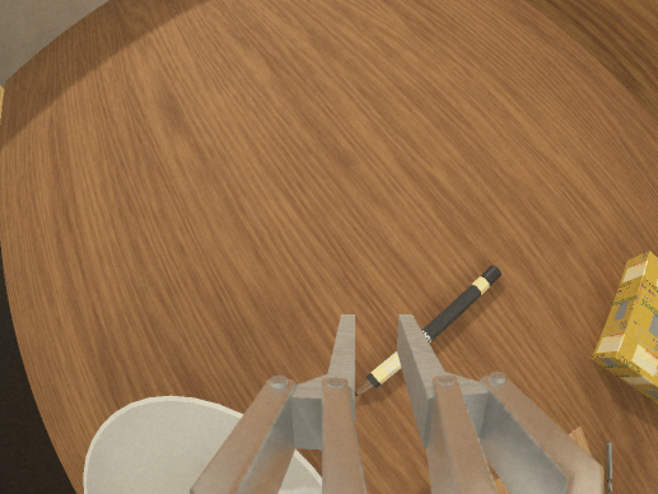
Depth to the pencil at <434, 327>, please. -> I'd say 22.2 cm.
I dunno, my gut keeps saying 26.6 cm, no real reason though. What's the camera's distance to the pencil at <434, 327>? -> 22.2 cm, roughly.
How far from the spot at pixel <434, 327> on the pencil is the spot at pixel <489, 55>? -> Around 27.6 cm, point to point.
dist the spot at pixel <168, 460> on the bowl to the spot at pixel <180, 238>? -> Approximately 16.9 cm.
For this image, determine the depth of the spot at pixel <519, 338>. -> It's 22.2 cm away.
